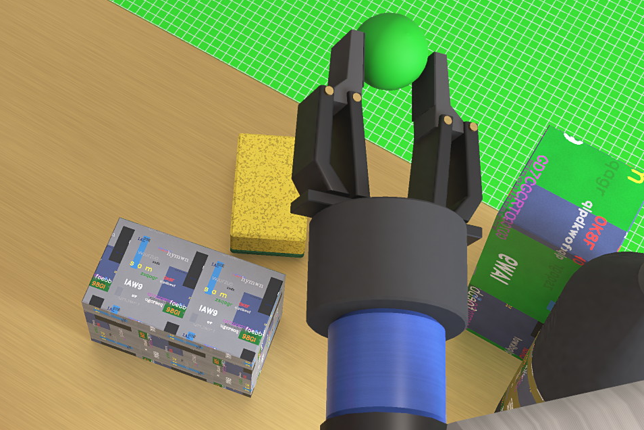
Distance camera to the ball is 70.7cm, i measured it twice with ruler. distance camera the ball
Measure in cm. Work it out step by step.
Distance ~ 70.7 cm (as stated)
So the depth is 70.7 cm.
